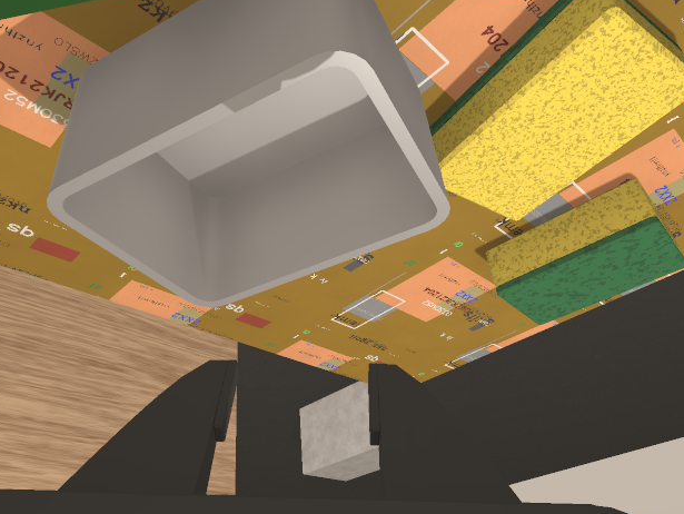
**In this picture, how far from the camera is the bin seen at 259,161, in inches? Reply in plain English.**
The depth is 11.8 inches.

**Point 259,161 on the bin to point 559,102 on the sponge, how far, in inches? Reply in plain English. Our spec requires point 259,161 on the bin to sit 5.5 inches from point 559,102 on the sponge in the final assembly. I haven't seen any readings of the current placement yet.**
They're about 5.9 inches apart.

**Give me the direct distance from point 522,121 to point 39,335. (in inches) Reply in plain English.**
Close to 24.1 inches.

